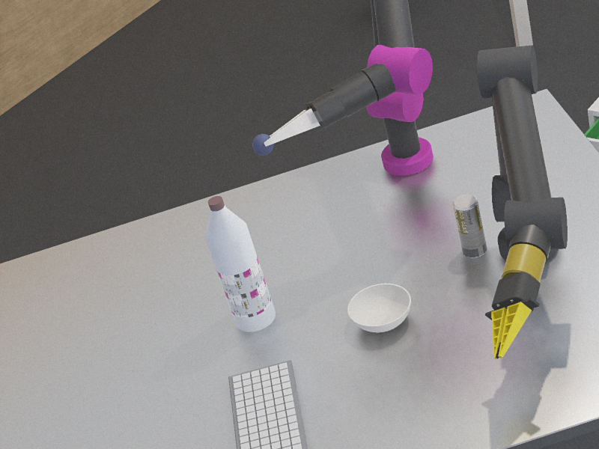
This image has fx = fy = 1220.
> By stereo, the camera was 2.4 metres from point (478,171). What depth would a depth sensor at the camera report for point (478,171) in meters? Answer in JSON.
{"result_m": 2.4}
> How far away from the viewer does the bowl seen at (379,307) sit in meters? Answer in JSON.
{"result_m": 2.14}
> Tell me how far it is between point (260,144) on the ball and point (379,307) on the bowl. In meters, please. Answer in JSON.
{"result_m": 0.35}
